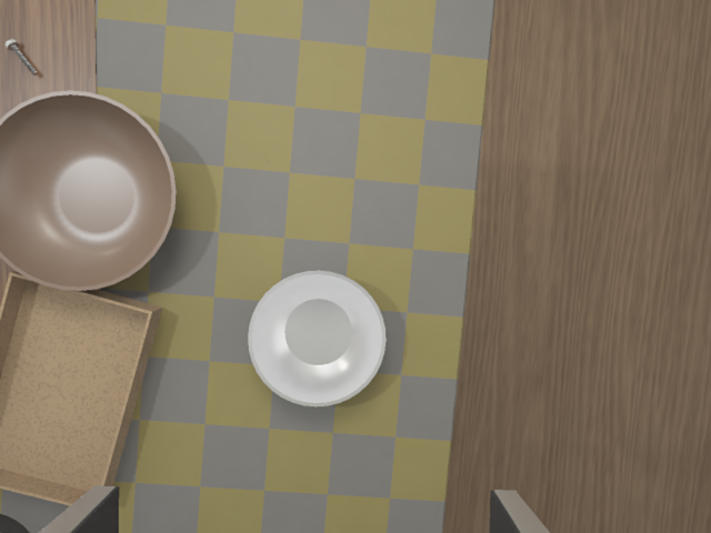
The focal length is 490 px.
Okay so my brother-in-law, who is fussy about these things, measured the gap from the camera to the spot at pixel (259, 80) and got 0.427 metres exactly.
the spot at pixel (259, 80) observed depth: 0.427 metres
